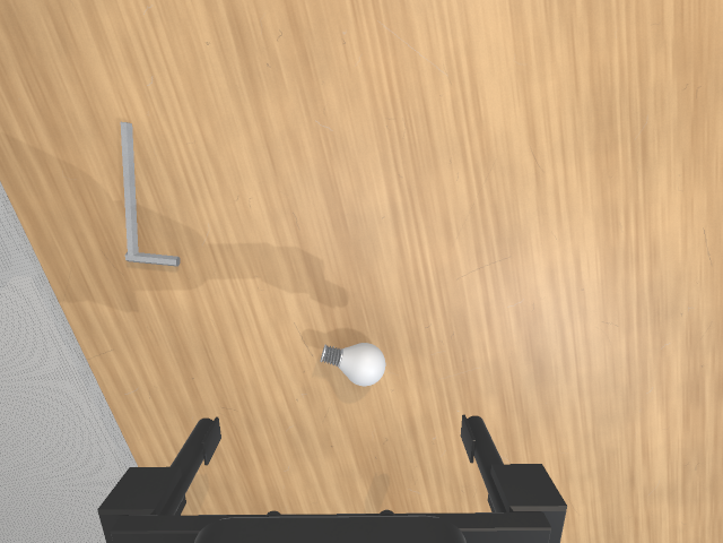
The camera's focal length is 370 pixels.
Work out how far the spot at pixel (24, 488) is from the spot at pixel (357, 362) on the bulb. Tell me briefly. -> Looks like 1469 mm.
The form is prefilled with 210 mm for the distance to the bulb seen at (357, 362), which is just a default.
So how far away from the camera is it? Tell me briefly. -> The bulb seen at (357, 362) sits about 220 mm away.
